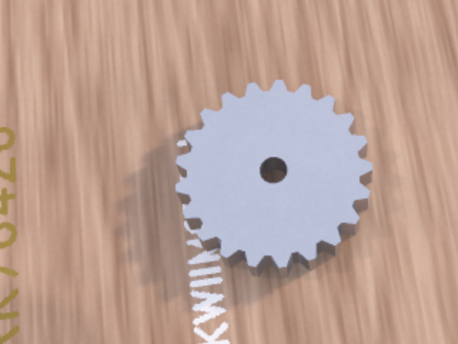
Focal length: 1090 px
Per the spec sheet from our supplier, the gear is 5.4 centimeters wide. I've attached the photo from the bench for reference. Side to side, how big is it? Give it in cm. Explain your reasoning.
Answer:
Actual span ≈ 5.4 cm (given)
There's nothing to calculate: the width is 5.4 cm.
